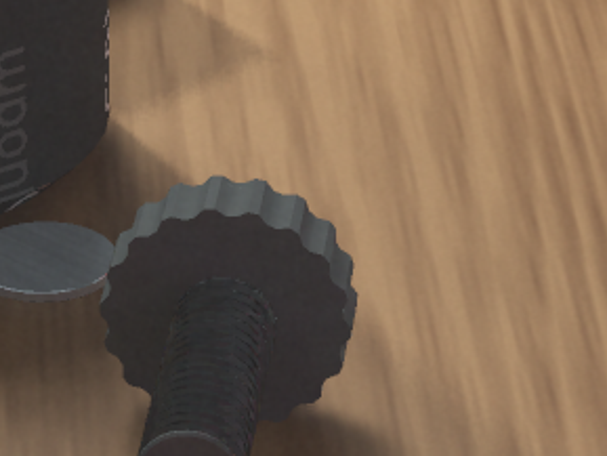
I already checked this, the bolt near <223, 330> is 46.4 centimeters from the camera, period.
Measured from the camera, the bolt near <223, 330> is 46.4 centimeters away.
